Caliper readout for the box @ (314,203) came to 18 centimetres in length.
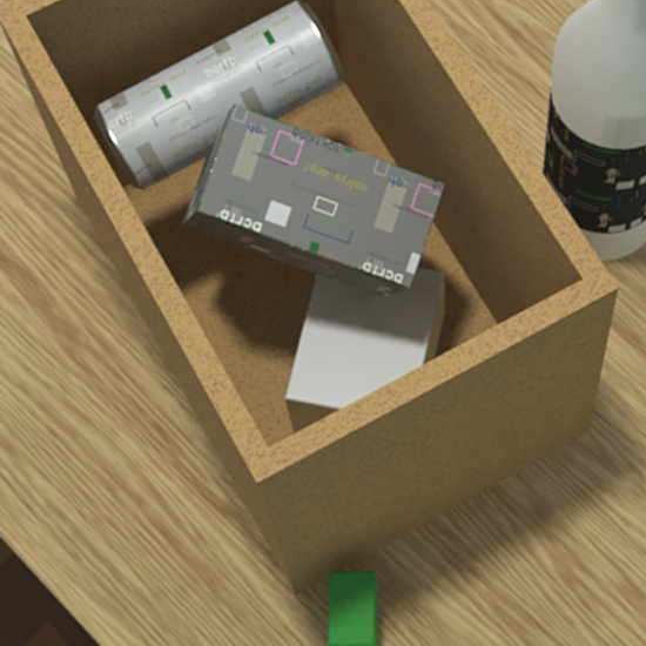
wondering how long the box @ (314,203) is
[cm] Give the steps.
True span ≈ 18.0 cm, as given
There's nothing to calculate: the length is 18.0 cm.
